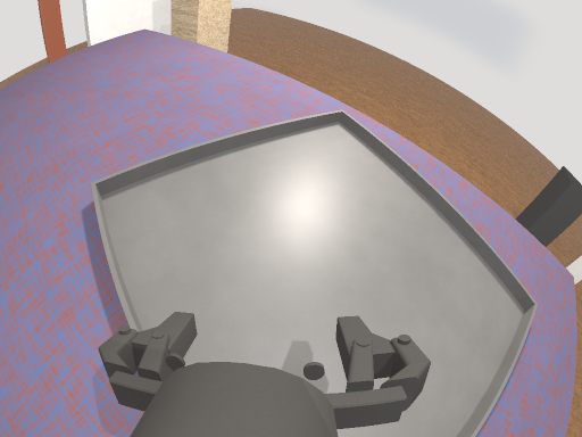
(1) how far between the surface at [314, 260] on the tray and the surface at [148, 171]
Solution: 15 cm.
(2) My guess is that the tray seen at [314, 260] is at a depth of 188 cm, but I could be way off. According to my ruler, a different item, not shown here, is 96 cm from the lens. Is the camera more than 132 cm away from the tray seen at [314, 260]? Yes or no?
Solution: No.
